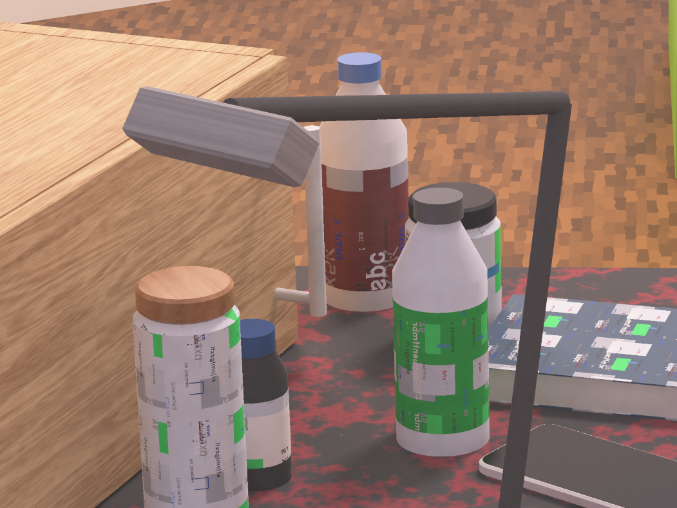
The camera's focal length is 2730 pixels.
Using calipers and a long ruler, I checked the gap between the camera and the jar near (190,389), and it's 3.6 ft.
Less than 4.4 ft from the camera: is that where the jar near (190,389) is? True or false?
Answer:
True.
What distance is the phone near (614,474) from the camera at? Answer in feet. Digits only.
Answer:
3.8
